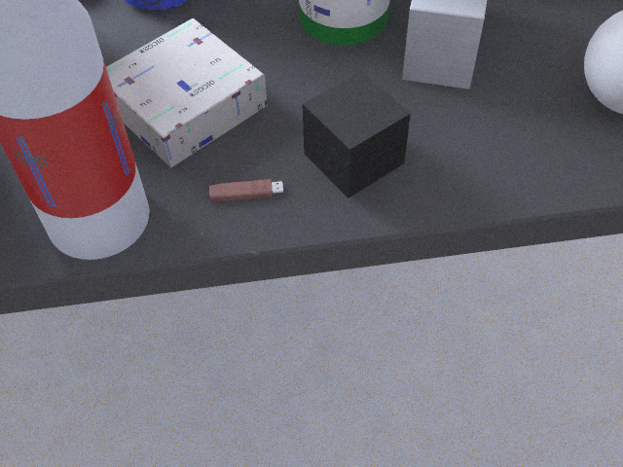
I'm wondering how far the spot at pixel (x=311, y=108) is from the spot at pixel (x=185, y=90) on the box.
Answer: approx. 8.5cm
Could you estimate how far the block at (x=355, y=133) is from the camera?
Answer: approx. 43.3cm
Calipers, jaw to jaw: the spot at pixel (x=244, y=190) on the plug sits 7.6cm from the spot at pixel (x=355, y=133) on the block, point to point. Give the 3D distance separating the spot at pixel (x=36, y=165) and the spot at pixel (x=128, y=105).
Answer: approx. 11cm
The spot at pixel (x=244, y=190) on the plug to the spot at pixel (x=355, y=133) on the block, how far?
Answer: 7.6cm
